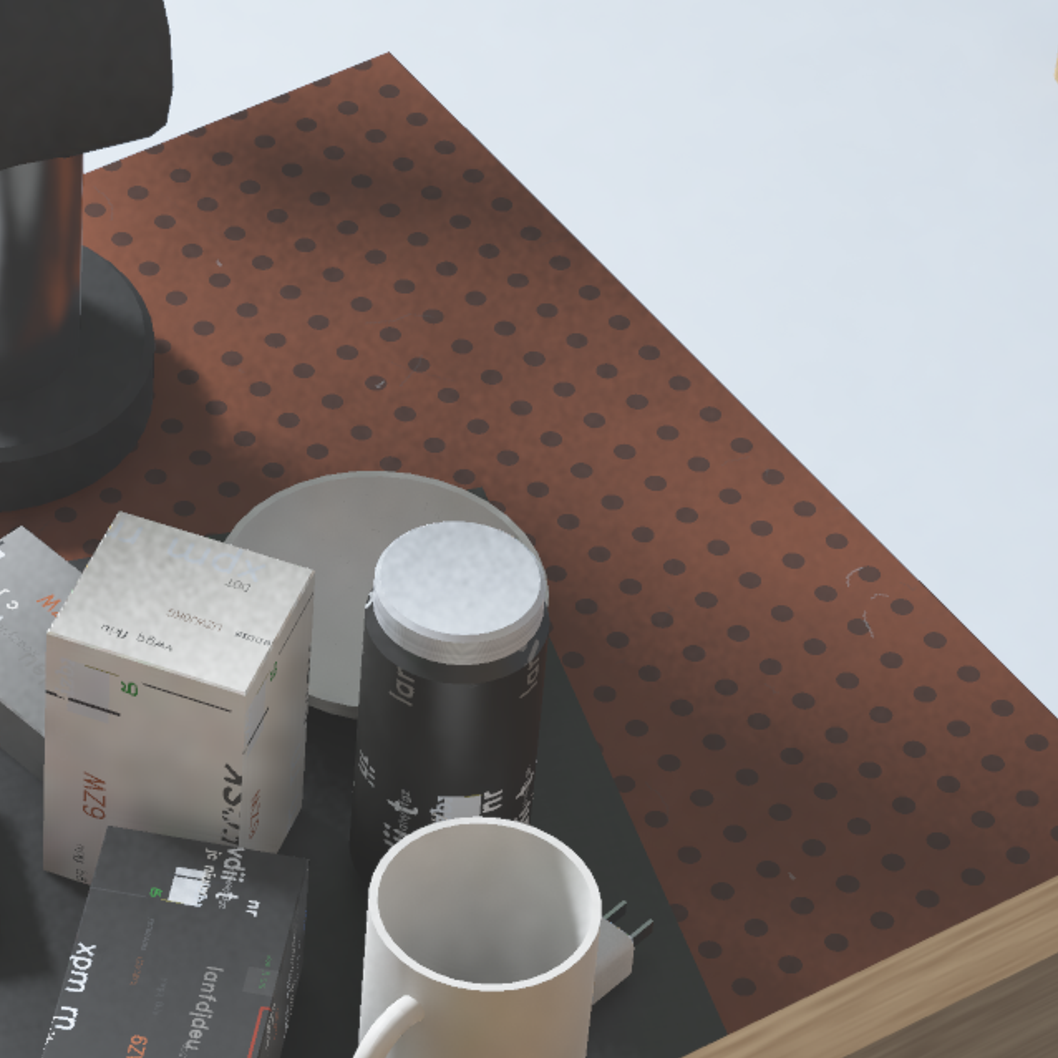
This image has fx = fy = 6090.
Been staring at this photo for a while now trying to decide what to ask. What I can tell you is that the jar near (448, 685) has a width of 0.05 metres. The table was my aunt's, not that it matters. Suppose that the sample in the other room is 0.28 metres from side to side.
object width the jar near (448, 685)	0.05 metres
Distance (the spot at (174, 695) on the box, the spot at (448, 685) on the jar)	0.08 metres
